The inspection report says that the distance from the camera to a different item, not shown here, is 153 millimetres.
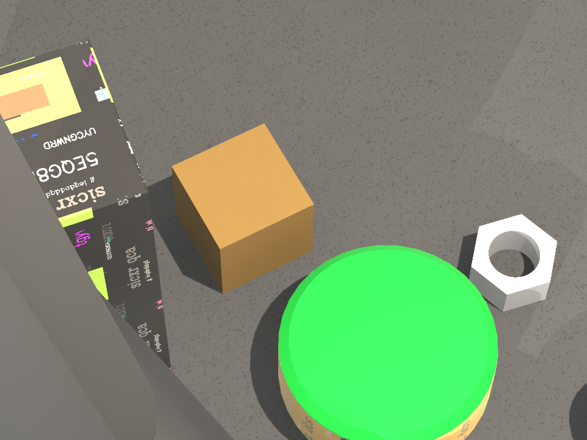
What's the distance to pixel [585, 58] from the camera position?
866 millimetres
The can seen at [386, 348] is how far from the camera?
766 millimetres
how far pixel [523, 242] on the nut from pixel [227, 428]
143 millimetres
